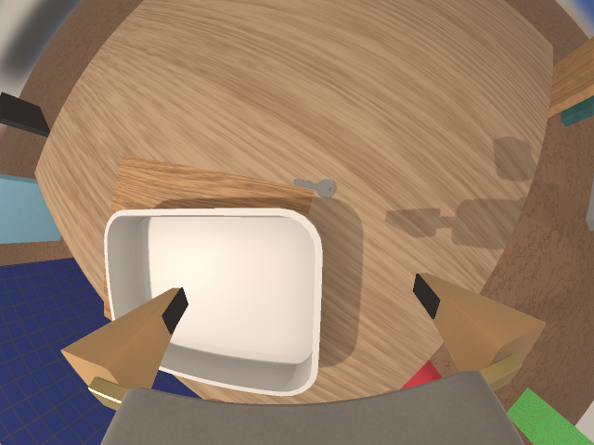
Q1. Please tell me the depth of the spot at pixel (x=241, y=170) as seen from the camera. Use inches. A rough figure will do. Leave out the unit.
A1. 11

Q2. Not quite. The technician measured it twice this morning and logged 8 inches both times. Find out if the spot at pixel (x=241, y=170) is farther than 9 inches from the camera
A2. No.

